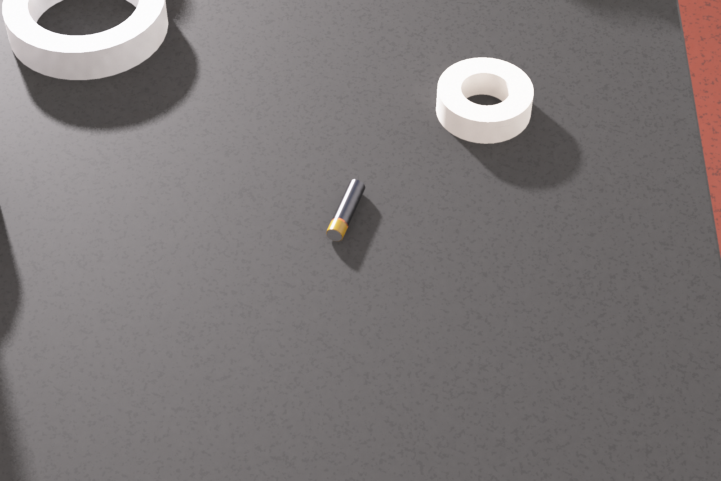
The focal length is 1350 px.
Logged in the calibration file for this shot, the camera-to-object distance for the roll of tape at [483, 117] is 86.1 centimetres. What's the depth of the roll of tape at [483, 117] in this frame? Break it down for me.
Depth = 86.1 cm, as given
Answer: 86.1 cm
